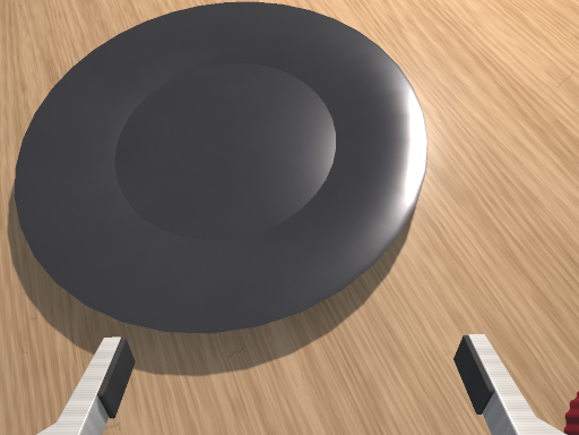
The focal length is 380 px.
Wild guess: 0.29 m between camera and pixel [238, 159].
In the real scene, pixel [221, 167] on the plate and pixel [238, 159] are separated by 0.01 m, point to point.
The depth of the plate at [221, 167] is 0.21 m.
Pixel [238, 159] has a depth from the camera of 0.21 m.
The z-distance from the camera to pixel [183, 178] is 0.21 m.
